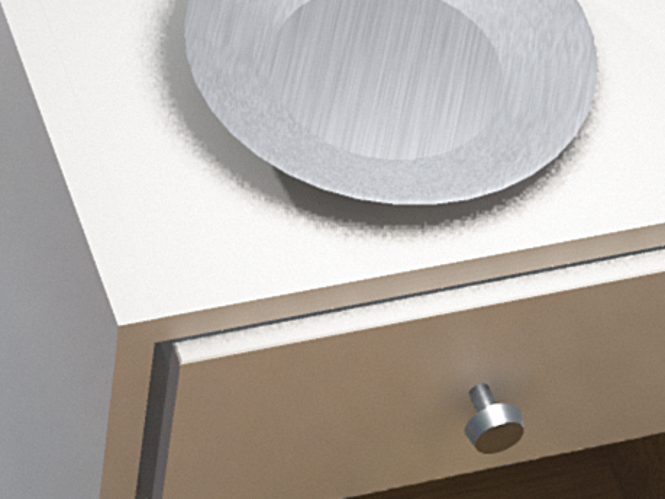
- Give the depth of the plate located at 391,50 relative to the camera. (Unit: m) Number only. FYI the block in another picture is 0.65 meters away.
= 1.62
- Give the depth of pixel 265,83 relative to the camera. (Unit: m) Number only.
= 1.59
